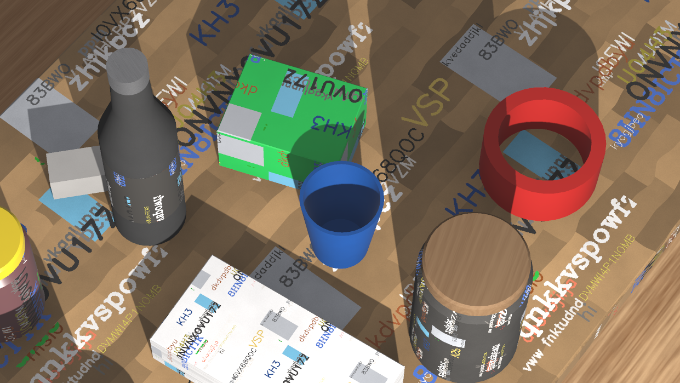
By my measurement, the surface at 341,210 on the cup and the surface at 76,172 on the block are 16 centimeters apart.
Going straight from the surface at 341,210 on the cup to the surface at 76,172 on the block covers 16 centimeters.
